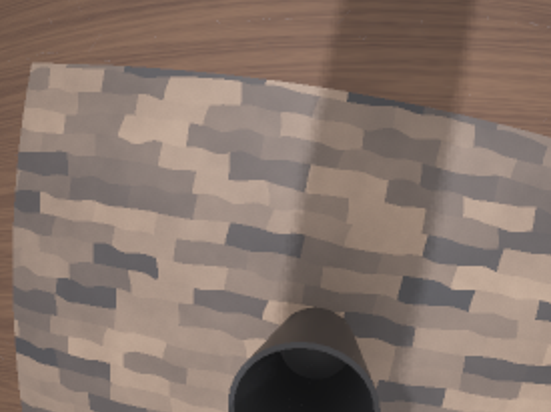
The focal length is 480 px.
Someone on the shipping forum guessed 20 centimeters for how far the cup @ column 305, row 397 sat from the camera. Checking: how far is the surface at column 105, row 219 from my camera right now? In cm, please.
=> About 32.1 centimeters
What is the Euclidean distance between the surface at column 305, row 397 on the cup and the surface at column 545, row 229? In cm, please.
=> About 19.2 centimeters
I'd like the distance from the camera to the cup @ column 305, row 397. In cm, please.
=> About 28.2 centimeters
